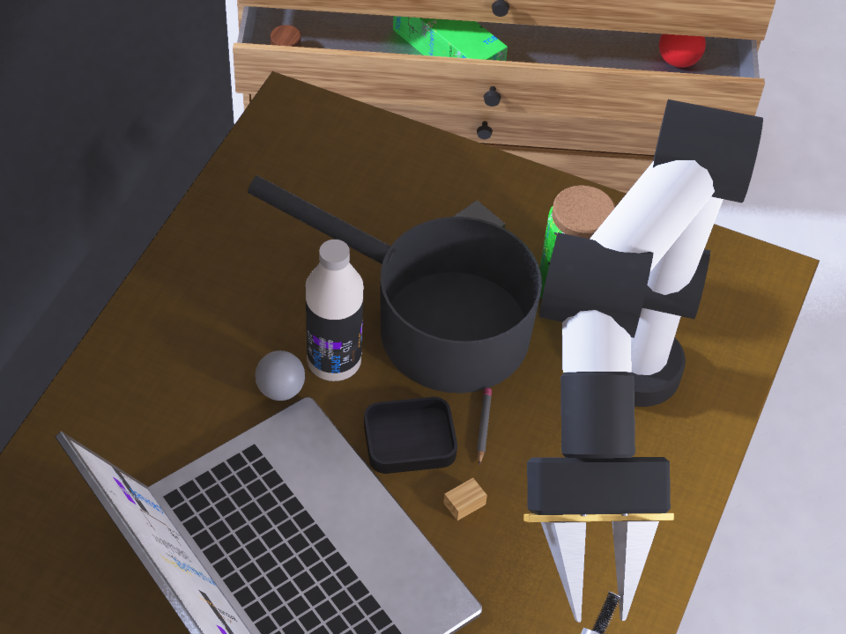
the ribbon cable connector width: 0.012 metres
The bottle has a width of 0.06 metres.
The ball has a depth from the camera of 1.64 metres.
